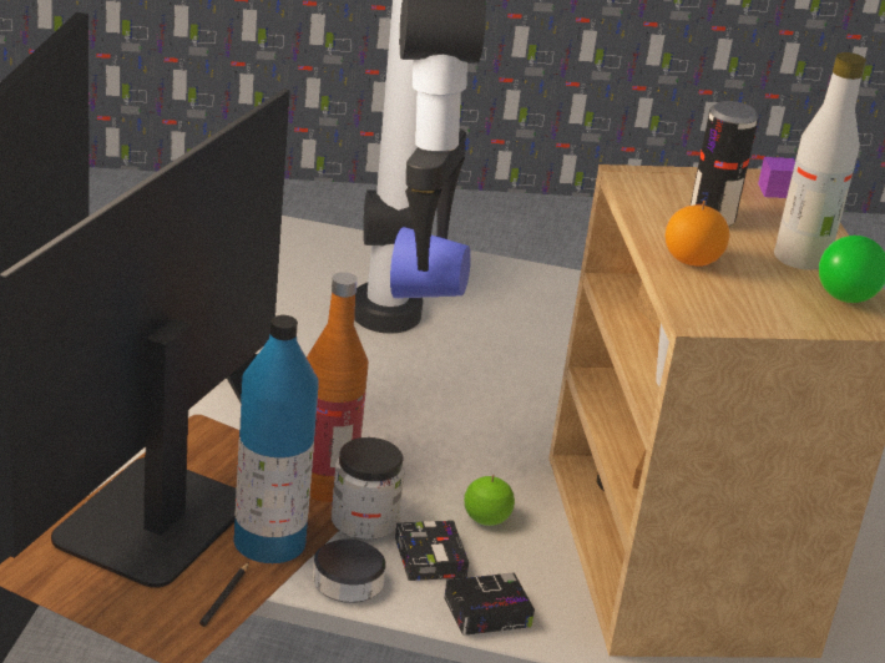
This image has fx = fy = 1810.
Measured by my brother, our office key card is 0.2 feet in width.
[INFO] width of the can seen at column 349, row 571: 0.3 feet
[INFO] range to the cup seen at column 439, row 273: 7 feet
